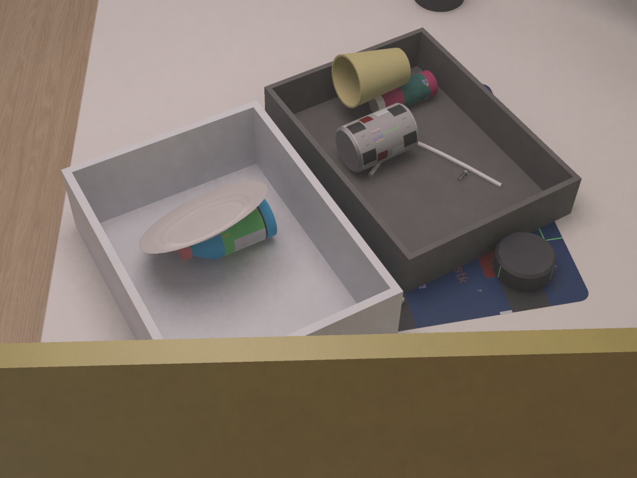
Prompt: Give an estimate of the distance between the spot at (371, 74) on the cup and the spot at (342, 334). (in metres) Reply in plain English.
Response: It comes to 0.47 m.

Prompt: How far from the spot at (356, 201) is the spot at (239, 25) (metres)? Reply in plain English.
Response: Looks like 0.52 m.

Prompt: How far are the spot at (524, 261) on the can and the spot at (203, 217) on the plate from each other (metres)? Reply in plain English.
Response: Around 0.45 m.

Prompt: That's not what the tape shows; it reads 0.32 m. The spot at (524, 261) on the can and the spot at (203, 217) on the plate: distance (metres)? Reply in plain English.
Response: That's given as 0.32 m.

